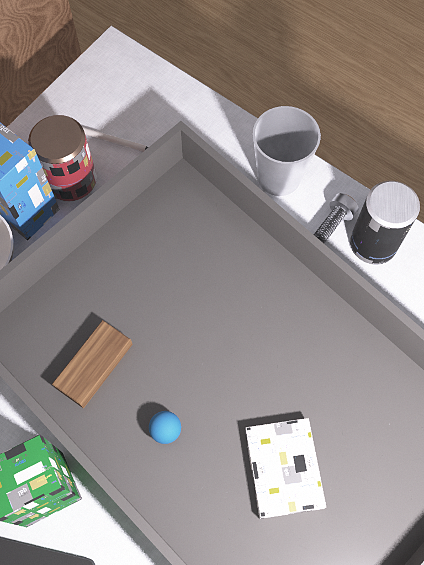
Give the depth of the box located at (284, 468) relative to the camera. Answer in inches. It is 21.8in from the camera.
The depth at the box located at (284, 468) is 21.8in.
